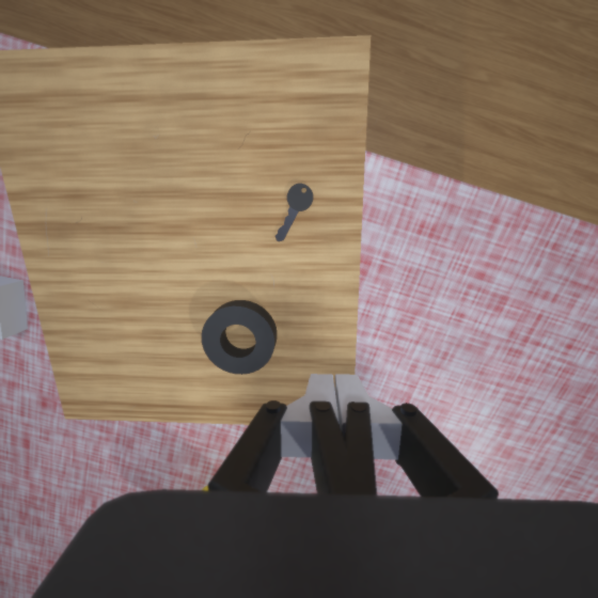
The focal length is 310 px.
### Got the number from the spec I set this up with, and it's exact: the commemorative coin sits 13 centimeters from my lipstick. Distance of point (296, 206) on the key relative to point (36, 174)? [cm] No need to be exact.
22 centimeters.

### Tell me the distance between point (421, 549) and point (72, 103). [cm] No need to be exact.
34 centimeters.

